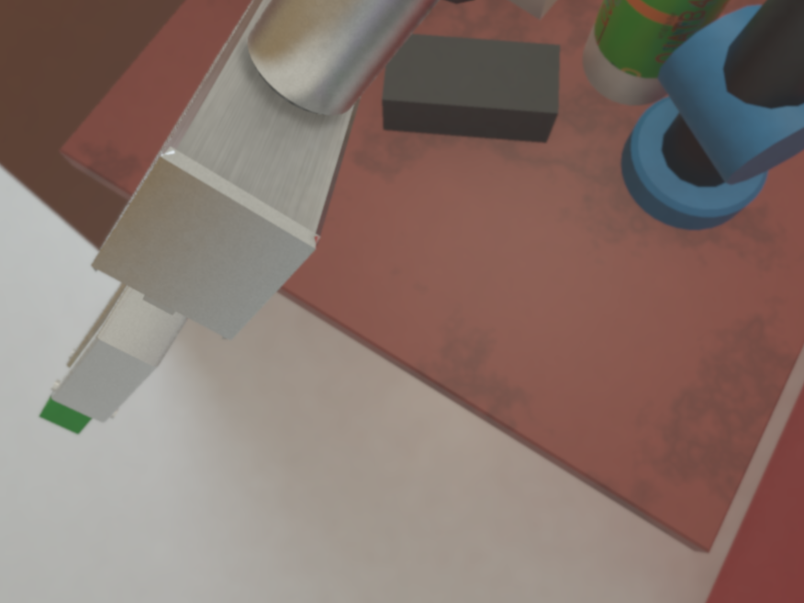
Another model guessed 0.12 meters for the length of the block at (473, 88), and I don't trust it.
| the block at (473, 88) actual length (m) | 0.123 |
